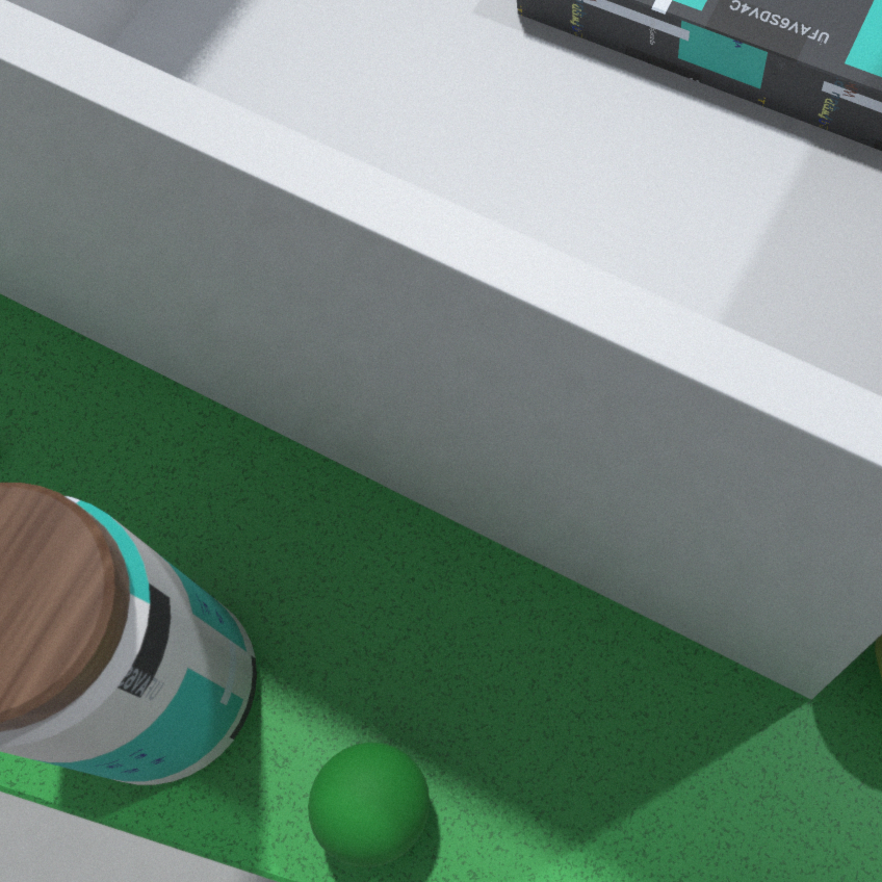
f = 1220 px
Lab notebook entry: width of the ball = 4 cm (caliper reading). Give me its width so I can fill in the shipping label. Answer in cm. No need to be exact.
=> 4 cm
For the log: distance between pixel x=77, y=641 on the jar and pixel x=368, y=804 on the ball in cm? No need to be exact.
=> 12 cm
